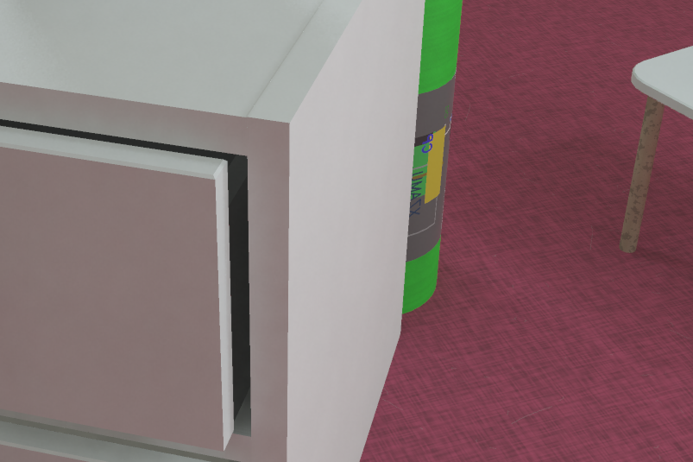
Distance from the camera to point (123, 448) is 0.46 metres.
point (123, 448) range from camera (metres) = 0.46
